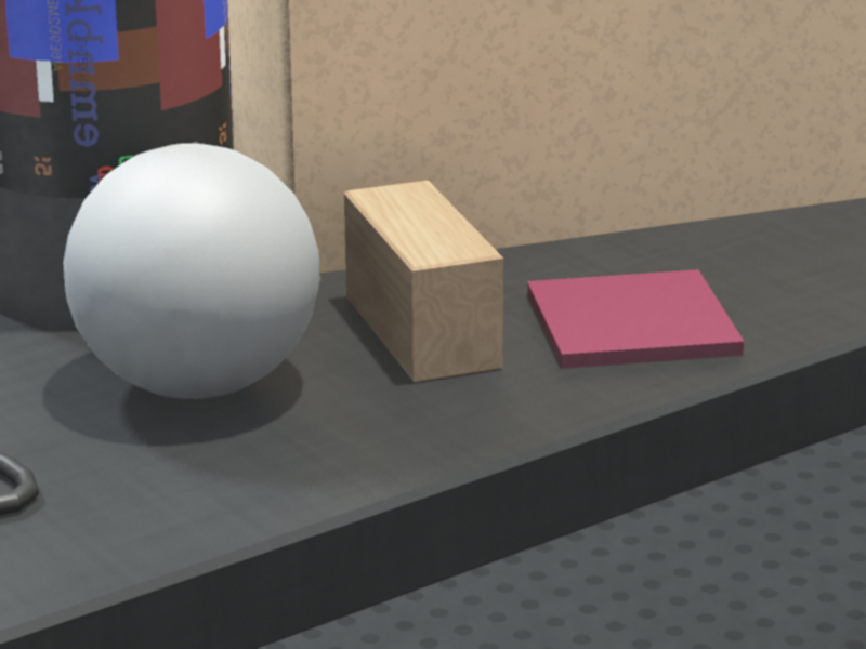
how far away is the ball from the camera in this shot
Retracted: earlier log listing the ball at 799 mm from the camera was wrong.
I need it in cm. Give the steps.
True size ≈ 6.5 cm
Opposite edges: (64, 271), (318, 271)
Size in the image = 318 - 64 = 254 px
Focal length ≈ 2570 px
Distance = focal length × true size / size in the image = 2570 × 6.5 / 254 = 65.8 cm
